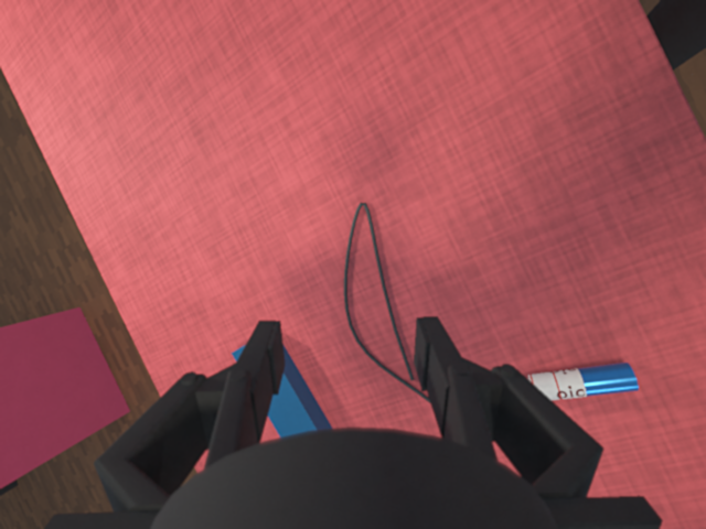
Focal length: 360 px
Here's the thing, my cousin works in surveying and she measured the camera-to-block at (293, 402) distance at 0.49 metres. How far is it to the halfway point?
0.245 metres.
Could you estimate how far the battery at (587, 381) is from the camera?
0.375 metres.
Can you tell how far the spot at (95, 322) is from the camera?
2.232 metres.
